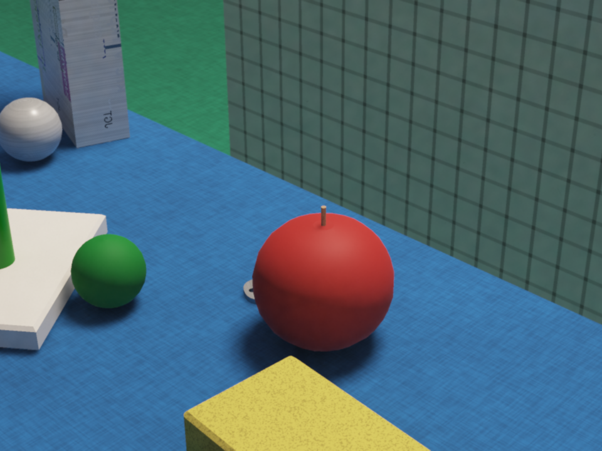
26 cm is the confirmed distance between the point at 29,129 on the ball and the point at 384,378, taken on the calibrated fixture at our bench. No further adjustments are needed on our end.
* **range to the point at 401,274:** 51.3 cm
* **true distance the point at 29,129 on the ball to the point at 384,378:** 26 cm
